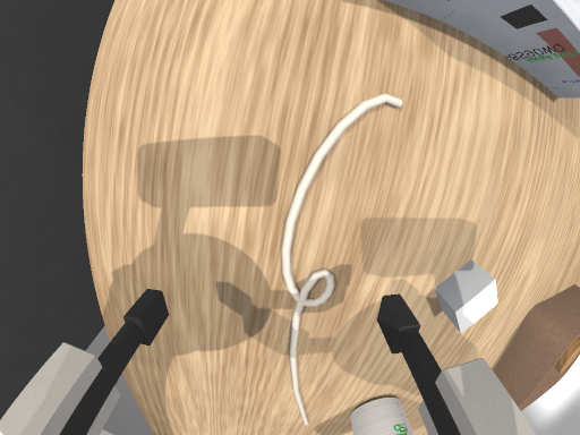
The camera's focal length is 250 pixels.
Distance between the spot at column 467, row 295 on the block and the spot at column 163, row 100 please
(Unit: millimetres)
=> 203 mm
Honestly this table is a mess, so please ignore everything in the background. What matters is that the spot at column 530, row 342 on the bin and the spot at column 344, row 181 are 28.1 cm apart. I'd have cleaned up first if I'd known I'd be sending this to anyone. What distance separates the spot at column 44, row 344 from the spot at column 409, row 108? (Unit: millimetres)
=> 594 mm
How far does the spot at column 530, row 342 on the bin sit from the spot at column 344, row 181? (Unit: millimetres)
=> 281 mm
